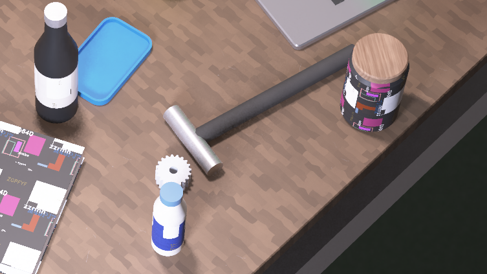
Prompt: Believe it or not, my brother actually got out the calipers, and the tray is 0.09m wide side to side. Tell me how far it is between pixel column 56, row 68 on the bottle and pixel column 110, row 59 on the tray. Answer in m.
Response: 0.2

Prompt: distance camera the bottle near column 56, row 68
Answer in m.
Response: 2.76

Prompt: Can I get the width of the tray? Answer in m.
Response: 0.09

